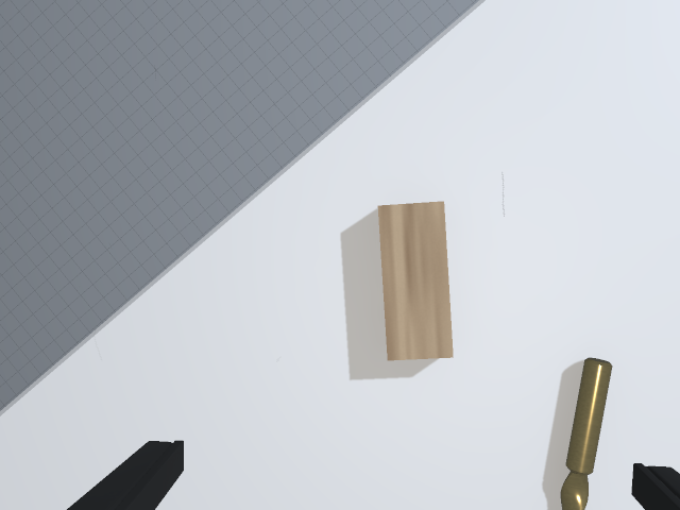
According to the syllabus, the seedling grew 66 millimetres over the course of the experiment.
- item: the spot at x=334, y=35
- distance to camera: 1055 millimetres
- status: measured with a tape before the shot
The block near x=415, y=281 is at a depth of 236 millimetres.
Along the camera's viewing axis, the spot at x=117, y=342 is 262 millimetres out.
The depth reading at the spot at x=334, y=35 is 1055 millimetres.
